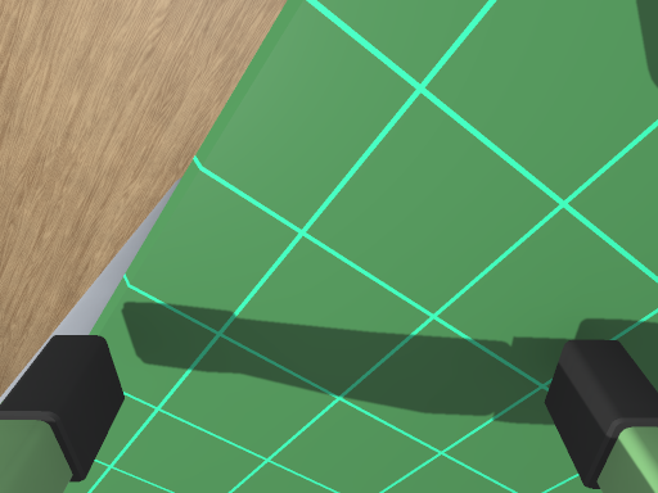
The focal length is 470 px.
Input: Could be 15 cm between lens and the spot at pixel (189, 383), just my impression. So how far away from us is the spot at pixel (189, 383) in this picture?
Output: 11 cm.
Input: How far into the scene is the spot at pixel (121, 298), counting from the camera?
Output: 9.7 cm.
